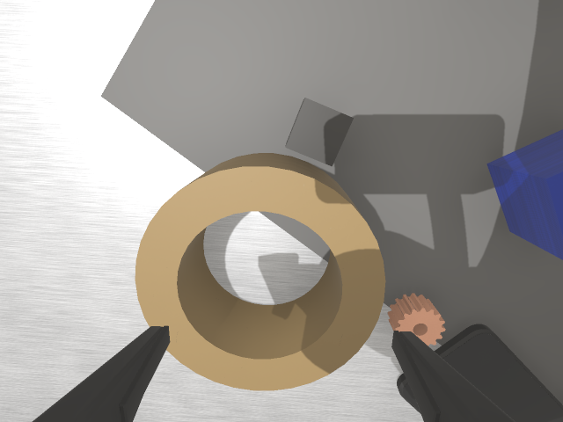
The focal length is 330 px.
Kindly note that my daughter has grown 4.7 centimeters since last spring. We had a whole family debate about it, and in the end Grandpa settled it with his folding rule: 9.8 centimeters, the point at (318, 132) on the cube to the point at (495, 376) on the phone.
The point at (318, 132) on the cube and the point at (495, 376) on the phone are 9.8 centimeters apart.
